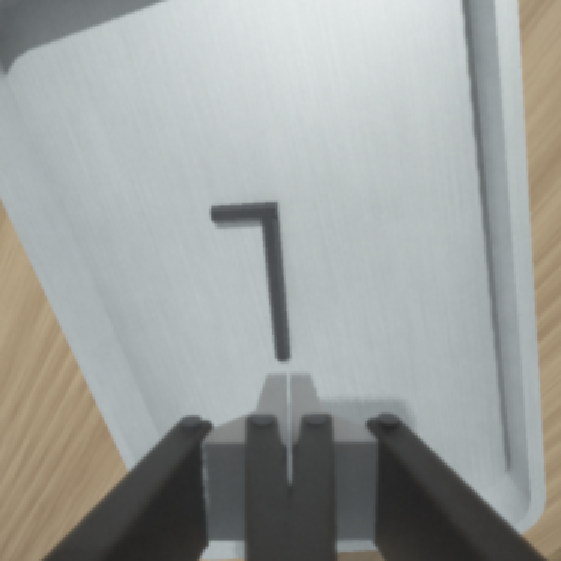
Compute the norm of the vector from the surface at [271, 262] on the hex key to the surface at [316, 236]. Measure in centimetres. 2.4
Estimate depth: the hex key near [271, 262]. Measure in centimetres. 19.1
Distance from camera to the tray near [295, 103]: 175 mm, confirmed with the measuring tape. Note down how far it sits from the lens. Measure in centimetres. 17.5
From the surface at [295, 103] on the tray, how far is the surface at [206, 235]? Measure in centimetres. 7
